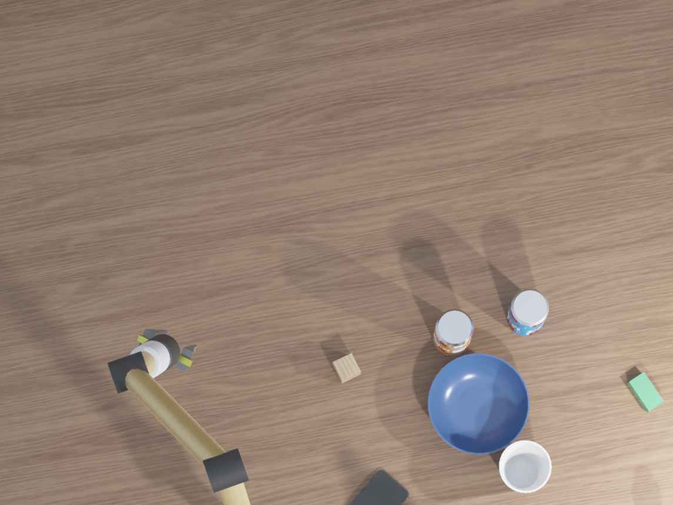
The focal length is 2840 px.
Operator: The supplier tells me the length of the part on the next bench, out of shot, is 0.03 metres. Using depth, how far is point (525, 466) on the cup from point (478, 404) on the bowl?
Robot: 0.14 metres.
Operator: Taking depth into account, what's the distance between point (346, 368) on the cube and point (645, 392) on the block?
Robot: 0.53 metres.
